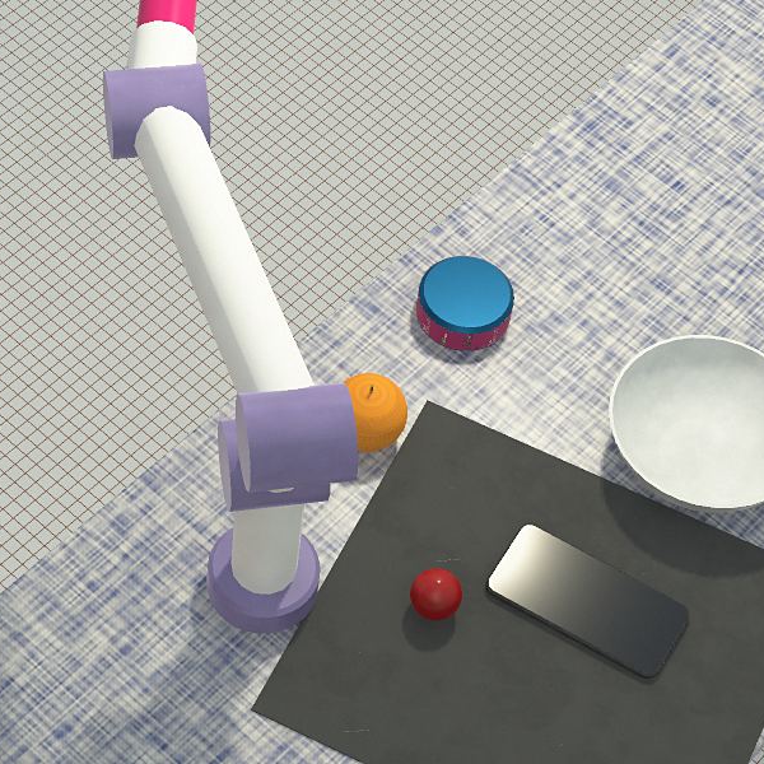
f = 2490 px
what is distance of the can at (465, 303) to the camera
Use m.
Measured from the camera, the can at (465, 303) is 2.19 metres away.

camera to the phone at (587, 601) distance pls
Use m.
Relative to the camera, the phone at (587, 601) sits at a depth of 2.06 metres.

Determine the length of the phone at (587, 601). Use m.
The true length of the phone at (587, 601), not its pixel size, is 0.16 metres.

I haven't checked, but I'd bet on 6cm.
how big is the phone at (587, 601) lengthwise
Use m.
The longest visible dimension of the phone at (587, 601) is 0.16 metres.

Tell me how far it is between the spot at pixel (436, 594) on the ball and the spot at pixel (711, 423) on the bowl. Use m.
In the real scene, the spot at pixel (436, 594) on the ball and the spot at pixel (711, 423) on the bowl are separated by 0.32 metres, point to point.

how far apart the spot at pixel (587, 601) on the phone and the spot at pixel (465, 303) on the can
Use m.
Straight-line distance, the spot at pixel (587, 601) on the phone to the spot at pixel (465, 303) on the can: 0.3 metres.

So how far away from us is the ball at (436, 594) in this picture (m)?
The depth of the ball at (436, 594) is 2.02 metres.

